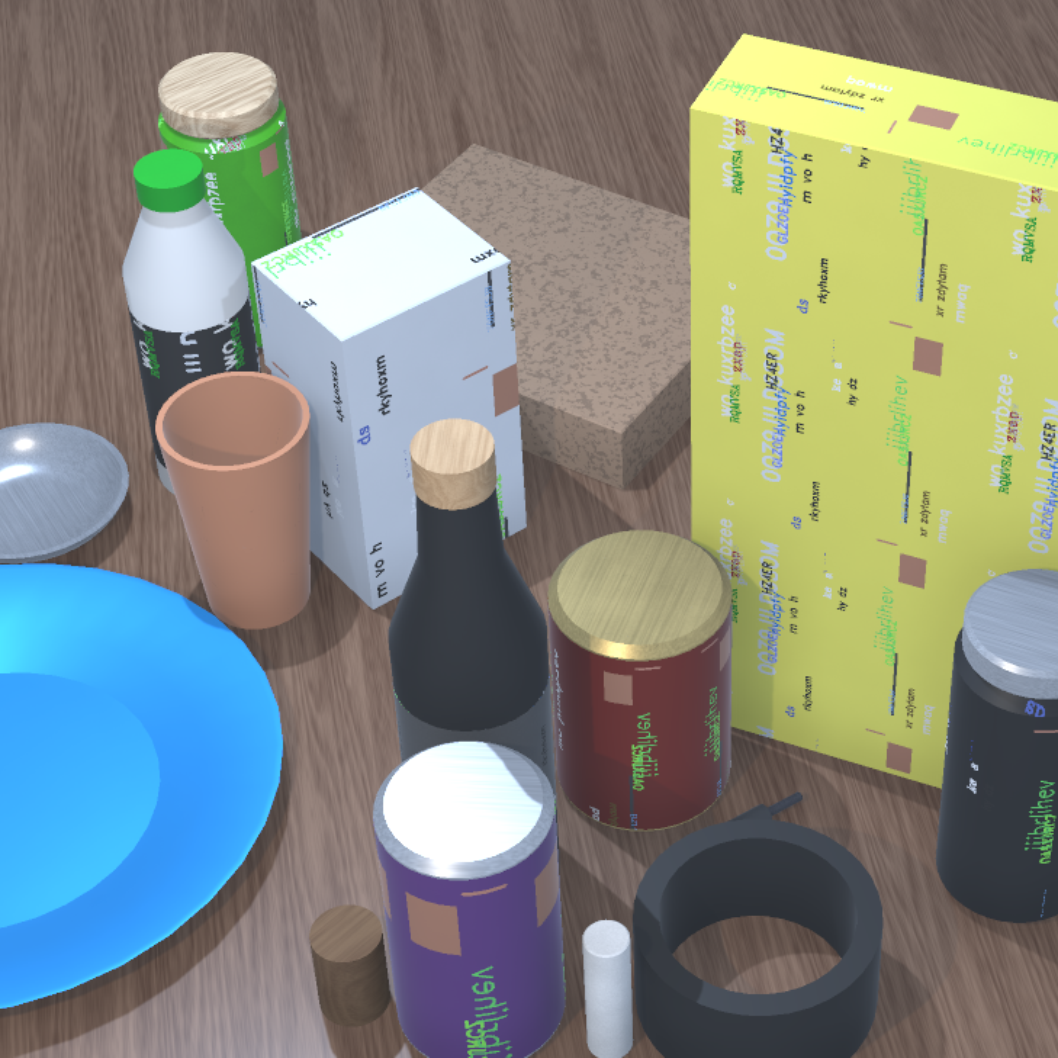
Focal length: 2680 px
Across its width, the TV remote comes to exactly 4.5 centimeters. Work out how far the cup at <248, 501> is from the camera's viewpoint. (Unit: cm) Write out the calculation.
Actual size ~ 5.6 cm
Edges: (177, 502), (310, 499)
Apparent size = sqrt((310 - 177)**2 + (502 - 499)**2) = 133 px
Depth = focal length * actual size / apparent size = 2680 * 5.6 / 133 = 112.8 cm
